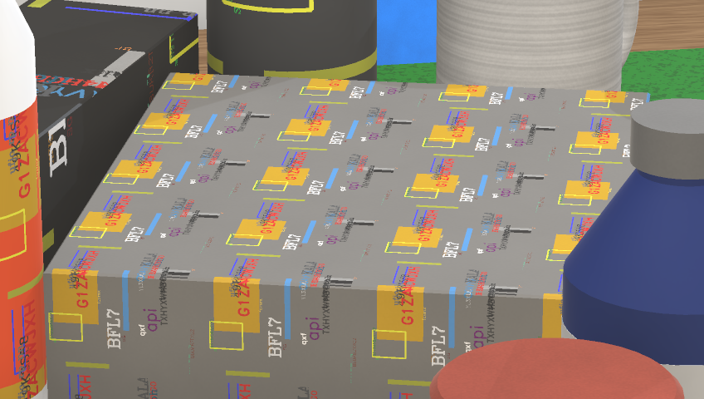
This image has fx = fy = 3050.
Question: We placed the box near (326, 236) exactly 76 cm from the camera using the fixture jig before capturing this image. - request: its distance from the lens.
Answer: Depth: 76 cm.

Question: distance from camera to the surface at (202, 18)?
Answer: The depth is 274.5 cm.

